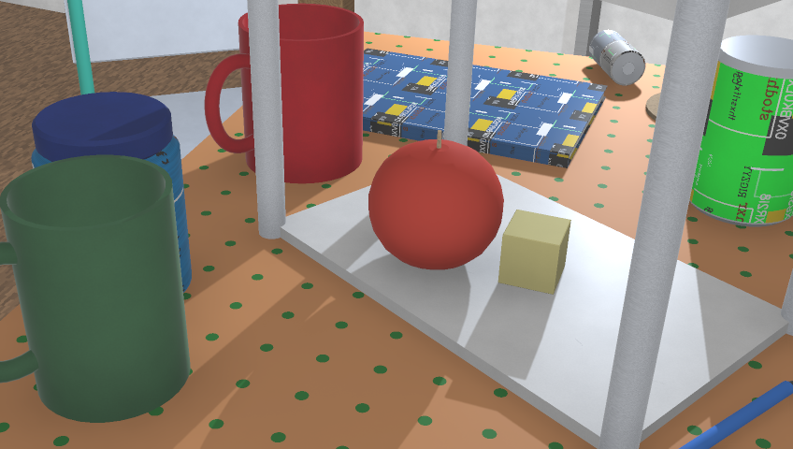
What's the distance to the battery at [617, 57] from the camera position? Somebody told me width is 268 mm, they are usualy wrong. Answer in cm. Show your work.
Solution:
True span ≈ 3.1 cm
Edges: (604, 70), (629, 45)
Apparent span = √((629 - 604)² + (70 - 45)²) = 35 px
Focal length ≈ 940 px
Depth = focal length · true span / apparent span = 940 · 3.1 / 35 = 83.3 cm
